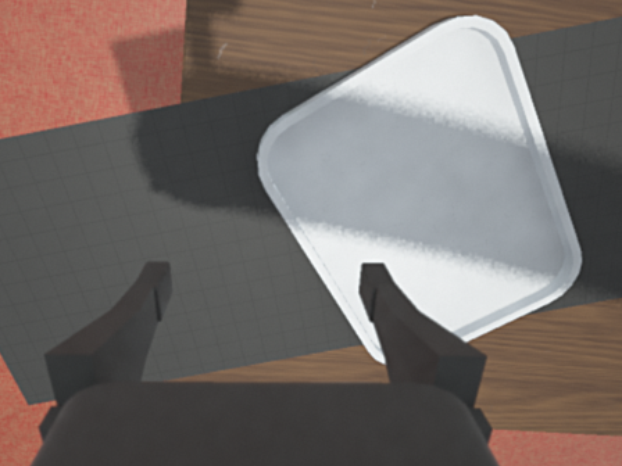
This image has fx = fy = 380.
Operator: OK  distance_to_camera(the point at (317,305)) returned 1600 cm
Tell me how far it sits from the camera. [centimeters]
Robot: Roughly 28.7 cm. The 1600 cm figure must have the wrong number or unit.
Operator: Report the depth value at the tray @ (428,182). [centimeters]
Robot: ~25.3 cm
